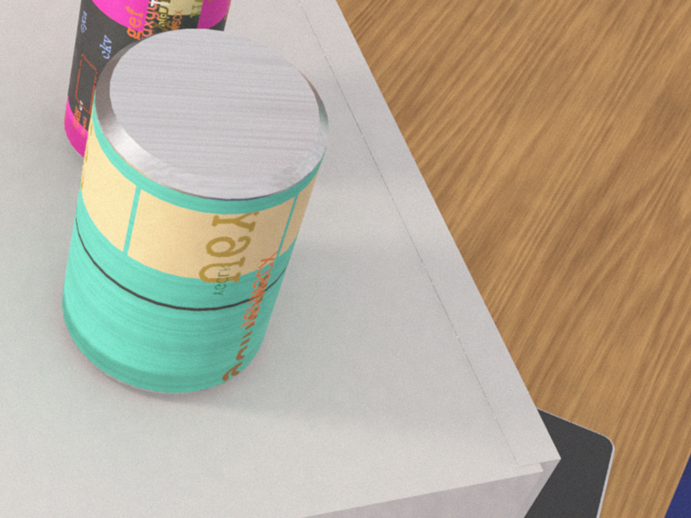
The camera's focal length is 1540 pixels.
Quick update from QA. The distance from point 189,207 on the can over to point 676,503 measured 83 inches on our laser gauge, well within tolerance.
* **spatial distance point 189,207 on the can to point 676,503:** 83 inches.
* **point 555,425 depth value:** 47 inches.
